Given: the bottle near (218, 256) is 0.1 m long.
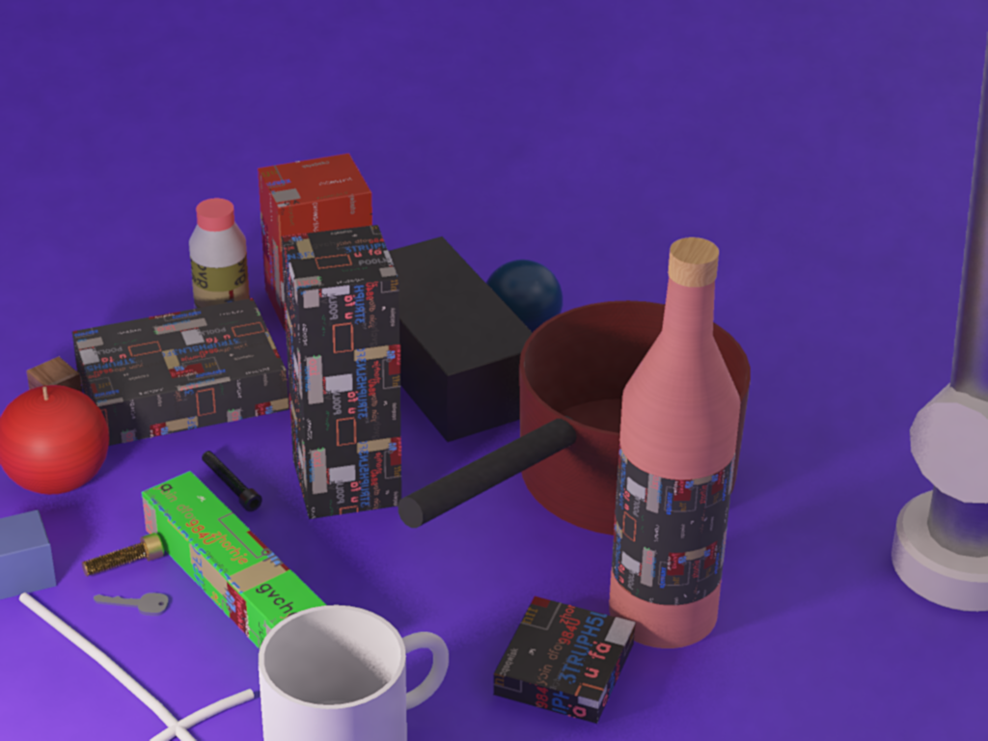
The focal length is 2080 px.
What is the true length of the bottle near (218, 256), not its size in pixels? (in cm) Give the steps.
Physical span ≈ 10.0 cm (as stated)
Answer: 10.0 cm
